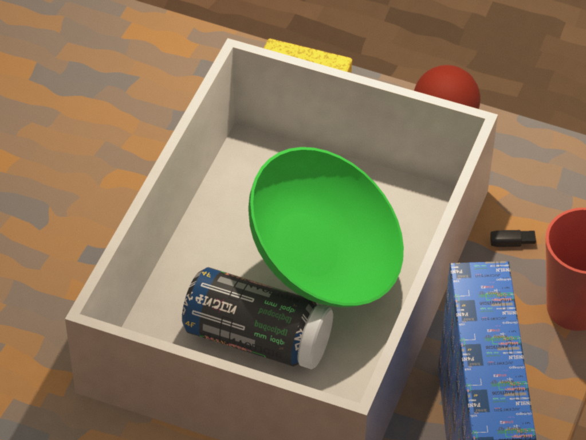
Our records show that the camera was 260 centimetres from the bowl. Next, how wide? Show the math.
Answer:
Depth ≈ 260.0 cm (given)
Edges: (262, 165), (387, 291)
Span in the image = sqrt((387 - 262)^2 + (291 - 165)^2) = 177 px
Focal length ≈ 1930 px
Physical span = depth * span in the image / focal length = 260.0 * 177 / 1930 = 23.8 cm
